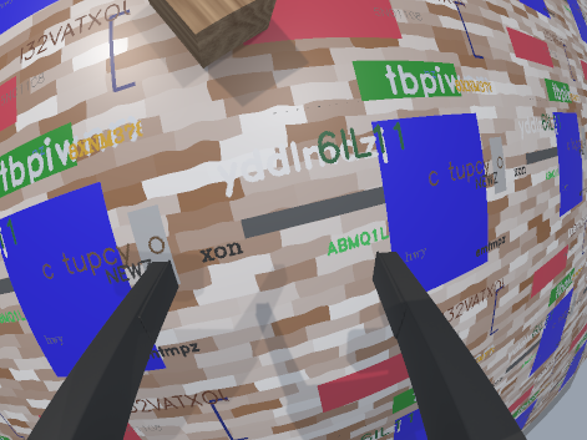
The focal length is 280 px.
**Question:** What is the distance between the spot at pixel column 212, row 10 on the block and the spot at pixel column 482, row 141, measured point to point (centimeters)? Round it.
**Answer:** Around 24 cm, point to point.

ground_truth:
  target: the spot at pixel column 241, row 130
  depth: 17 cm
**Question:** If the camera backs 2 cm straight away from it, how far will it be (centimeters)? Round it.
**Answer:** Going by the figure you gave, it's 19 cm.

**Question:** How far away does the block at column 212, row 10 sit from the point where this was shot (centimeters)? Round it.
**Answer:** It's 11 cm away.

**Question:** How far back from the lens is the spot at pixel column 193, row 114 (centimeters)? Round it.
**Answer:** The camera is 16 cm from the spot at pixel column 193, row 114.

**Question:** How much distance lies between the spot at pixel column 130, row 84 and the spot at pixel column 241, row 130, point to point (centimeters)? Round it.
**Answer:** 8 cm

